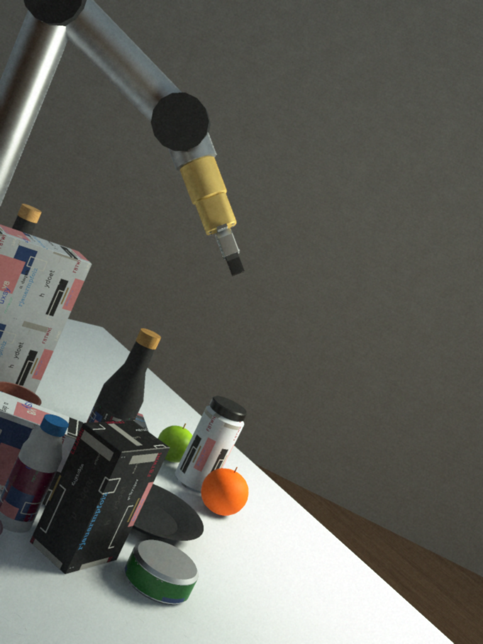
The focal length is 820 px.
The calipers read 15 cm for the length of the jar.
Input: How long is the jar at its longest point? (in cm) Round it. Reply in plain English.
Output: Using the given value, 15 cm.
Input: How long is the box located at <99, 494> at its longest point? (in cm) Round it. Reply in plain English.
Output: 18 cm.
